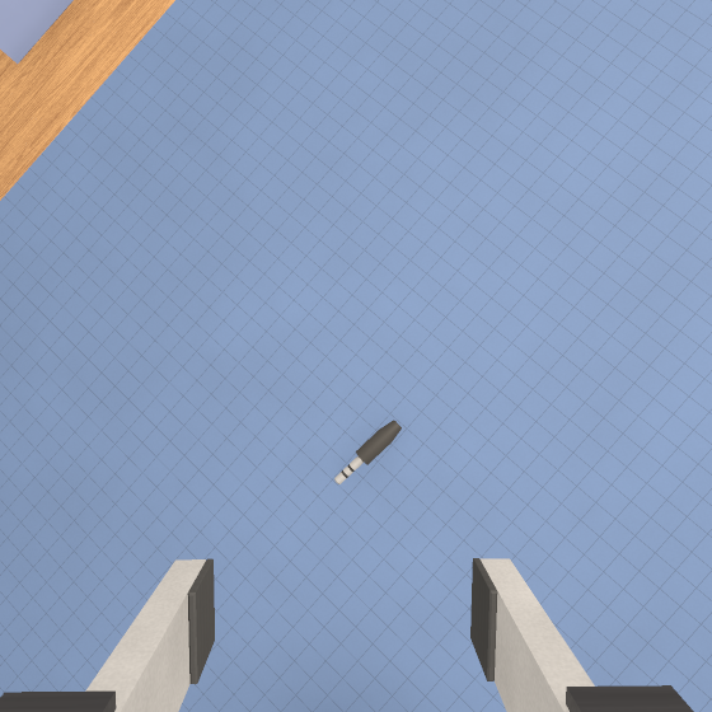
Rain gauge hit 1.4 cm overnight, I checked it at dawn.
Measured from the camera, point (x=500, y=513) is 19.1 cm away.
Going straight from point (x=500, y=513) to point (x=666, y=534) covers 6.1 cm.
